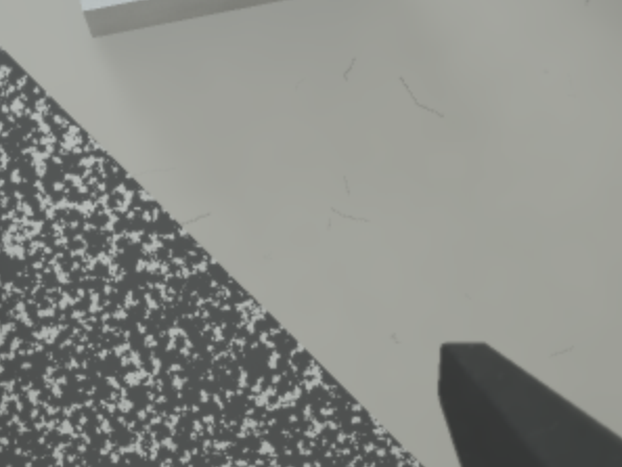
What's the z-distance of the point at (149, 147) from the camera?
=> About 309 millimetres
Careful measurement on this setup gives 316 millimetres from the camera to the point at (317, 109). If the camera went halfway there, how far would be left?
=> 158 millimetres
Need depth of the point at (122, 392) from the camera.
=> About 306 millimetres
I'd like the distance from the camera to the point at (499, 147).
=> About 322 millimetres
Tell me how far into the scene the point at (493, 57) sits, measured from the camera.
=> About 324 millimetres
